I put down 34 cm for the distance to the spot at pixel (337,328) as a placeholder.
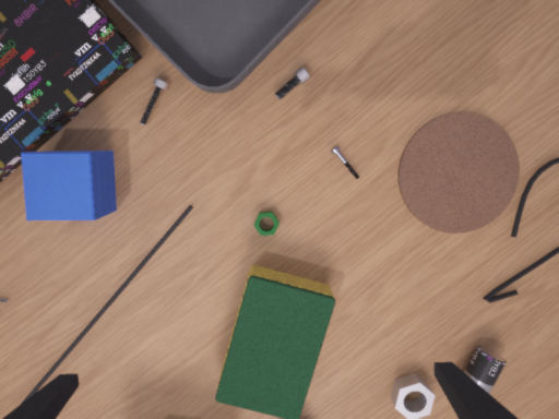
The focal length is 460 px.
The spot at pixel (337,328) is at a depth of 41 cm.
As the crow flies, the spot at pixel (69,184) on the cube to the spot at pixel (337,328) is 25 cm.
